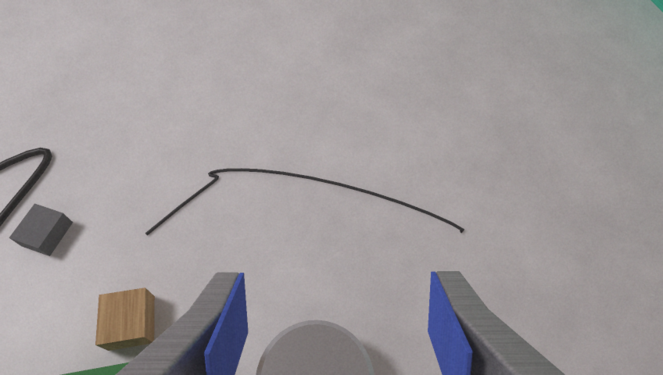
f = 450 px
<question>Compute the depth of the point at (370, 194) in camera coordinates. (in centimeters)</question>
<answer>42.9</answer>
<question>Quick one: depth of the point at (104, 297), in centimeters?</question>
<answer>34.9</answer>
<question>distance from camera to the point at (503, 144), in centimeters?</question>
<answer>46.7</answer>
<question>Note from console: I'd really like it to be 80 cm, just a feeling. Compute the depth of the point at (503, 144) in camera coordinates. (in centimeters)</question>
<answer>46.7</answer>
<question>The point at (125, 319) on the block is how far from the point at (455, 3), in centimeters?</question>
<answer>51.1</answer>
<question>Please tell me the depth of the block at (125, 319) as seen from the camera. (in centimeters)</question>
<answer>34.2</answer>
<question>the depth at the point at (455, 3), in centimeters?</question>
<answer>57.1</answer>
